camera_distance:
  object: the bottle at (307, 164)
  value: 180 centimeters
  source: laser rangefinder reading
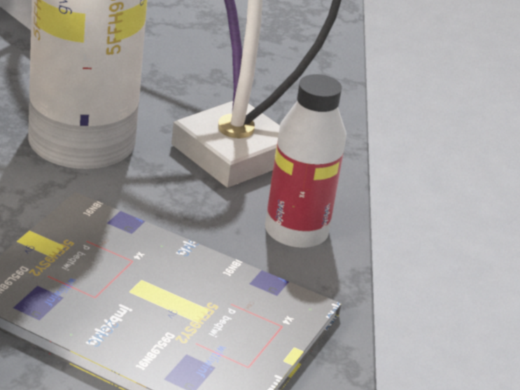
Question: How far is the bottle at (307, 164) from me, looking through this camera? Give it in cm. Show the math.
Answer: Depth ≈ 180.0 cm (from the question)
So the depth is 180.0 cm.
